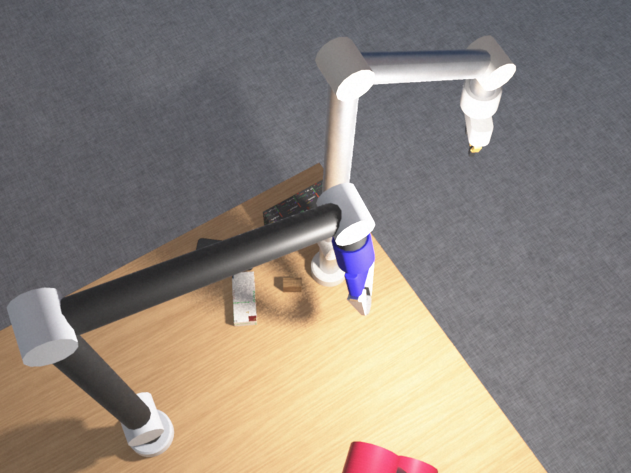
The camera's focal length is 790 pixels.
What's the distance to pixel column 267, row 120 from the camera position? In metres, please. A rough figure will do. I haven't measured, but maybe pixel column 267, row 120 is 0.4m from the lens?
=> 3.2m.
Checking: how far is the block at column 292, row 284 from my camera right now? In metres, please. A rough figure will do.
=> 1.8m.
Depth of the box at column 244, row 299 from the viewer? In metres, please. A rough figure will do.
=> 1.8m.
